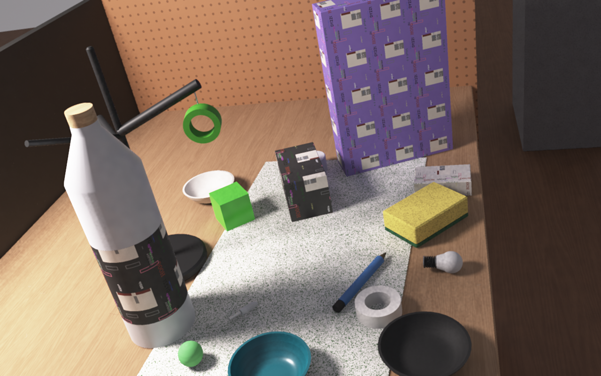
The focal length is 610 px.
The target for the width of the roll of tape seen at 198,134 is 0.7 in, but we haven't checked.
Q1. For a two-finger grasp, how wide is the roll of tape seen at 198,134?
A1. 1.9 in

